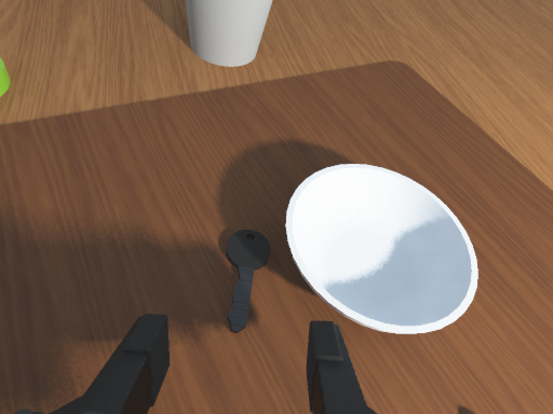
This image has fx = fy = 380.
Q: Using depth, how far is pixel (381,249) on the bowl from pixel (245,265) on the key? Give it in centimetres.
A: roughly 7.2 centimeters
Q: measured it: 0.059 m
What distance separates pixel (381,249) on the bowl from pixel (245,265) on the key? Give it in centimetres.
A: 5.9 centimeters
